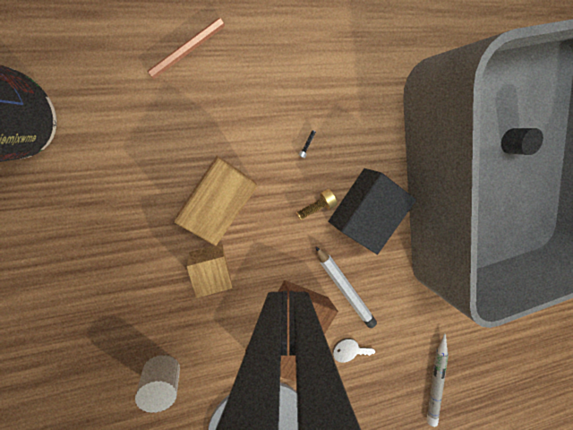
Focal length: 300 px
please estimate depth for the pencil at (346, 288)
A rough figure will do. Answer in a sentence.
The range from the camera to the pencil at (346, 288) is 26 centimetres.
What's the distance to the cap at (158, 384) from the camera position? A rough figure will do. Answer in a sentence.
Relative to the camera, the cap at (158, 384) sits at a depth of 22 centimetres.
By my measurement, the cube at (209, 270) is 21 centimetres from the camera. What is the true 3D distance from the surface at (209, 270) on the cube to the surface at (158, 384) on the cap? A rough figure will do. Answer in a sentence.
The surface at (209, 270) on the cube and the surface at (158, 384) on the cap are 10 centimetres apart.
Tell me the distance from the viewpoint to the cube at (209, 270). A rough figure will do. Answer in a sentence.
The camera sees the cube at (209, 270) at a depth of 21 centimetres.
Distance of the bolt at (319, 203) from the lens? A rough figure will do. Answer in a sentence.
The camera sees the bolt at (319, 203) at a depth of 23 centimetres.
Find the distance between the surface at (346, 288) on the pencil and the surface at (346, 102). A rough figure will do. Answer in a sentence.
Measured point to point, the surface at (346, 288) on the pencil and the surface at (346, 102) are 16 centimetres apart.
